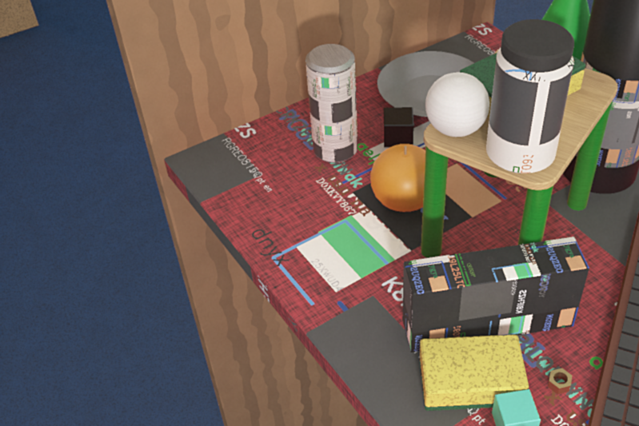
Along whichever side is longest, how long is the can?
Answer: ~13.8 centimetres
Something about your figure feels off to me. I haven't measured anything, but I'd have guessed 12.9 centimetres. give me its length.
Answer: ~13.8 centimetres
